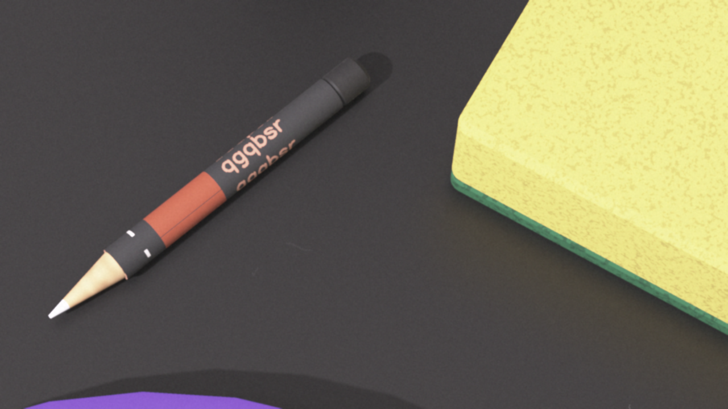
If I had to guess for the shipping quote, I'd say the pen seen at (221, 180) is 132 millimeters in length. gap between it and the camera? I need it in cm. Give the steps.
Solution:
Real size ≈ 9.5 cm
Opposite edges: (49, 316), (364, 67)
Apparent size = √((364 - 49)² + (316 - 67)²) = 402 px
Focal length ≈ 2340 px
Depth = focal length × real size / apparent size = 2340 × 9.5 / 402 = 55.3 cm
